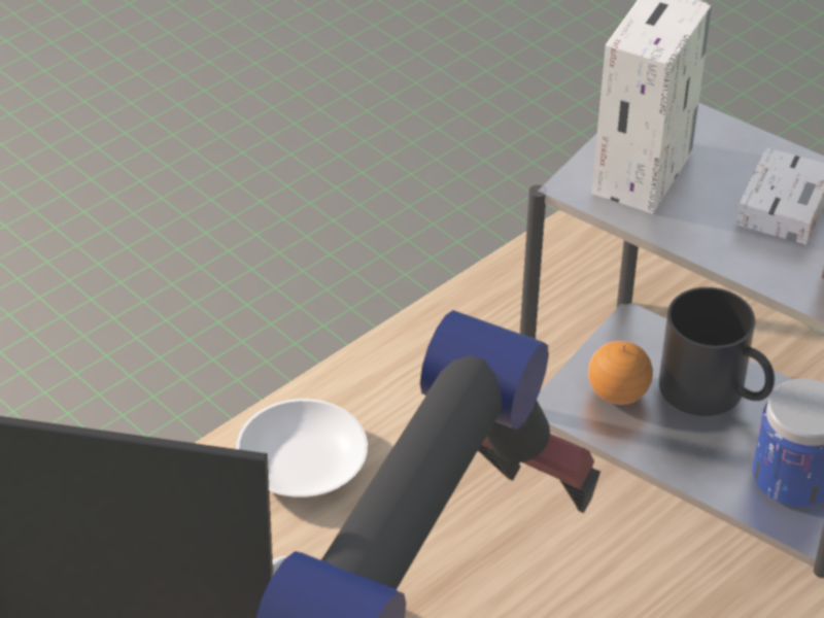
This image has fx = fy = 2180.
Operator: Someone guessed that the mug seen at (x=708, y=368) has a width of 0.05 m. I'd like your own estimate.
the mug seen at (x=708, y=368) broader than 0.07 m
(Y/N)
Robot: Y
